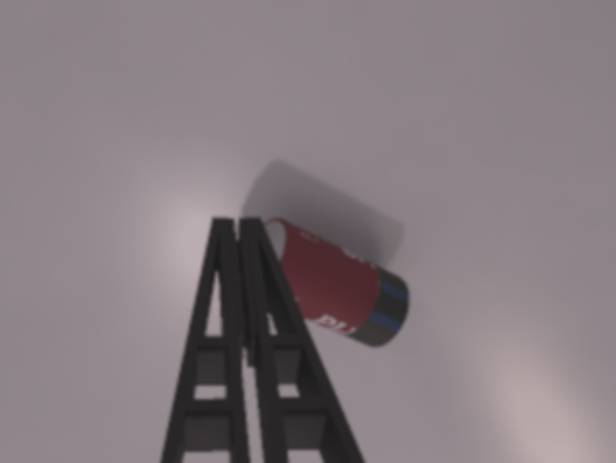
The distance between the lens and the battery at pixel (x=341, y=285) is 9 inches.
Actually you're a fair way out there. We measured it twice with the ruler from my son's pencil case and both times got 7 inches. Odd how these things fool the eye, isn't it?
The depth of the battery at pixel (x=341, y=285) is 7 inches.
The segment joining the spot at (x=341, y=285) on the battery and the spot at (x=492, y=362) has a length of 3 inches.
